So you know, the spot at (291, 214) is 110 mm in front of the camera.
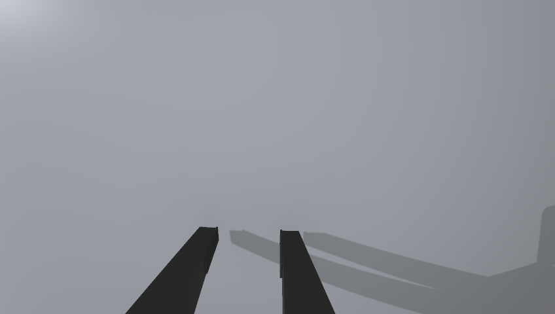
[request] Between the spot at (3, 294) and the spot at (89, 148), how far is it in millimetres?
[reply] 241
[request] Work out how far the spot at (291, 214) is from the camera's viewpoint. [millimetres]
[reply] 110
